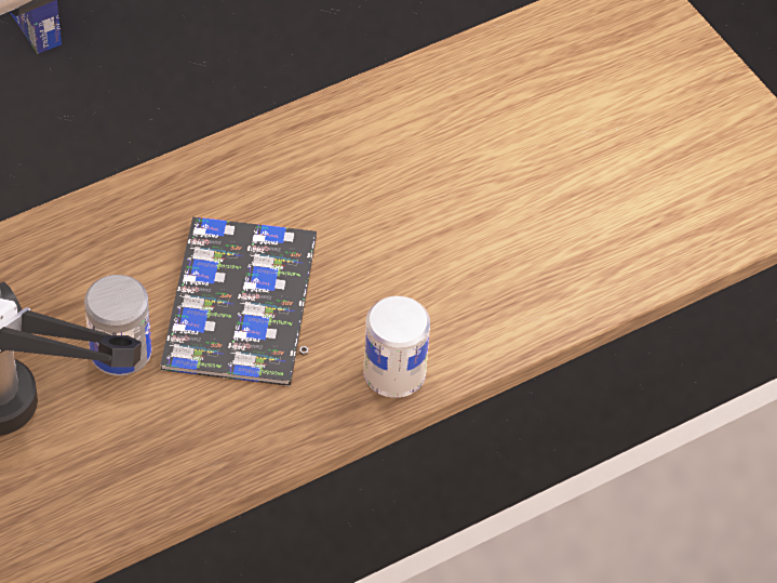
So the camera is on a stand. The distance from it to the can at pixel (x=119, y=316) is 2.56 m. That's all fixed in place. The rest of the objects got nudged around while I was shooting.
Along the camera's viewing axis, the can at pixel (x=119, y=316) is 2.56 m out.
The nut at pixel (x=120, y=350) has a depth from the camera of 2.25 m.
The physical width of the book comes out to 0.15 m.
